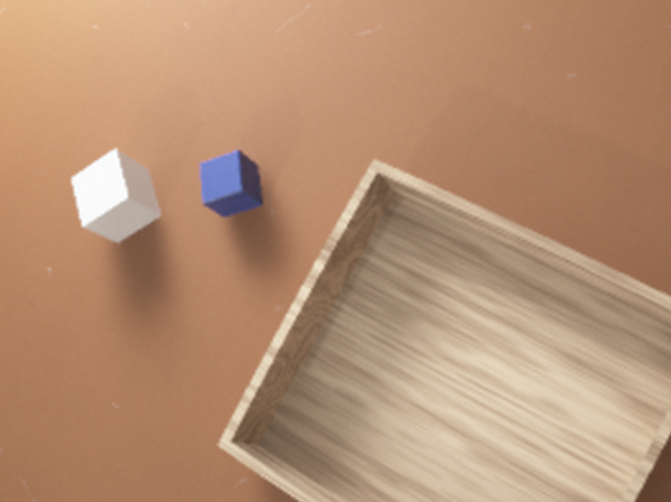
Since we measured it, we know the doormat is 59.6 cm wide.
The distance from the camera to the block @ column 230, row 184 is 48.2 cm.
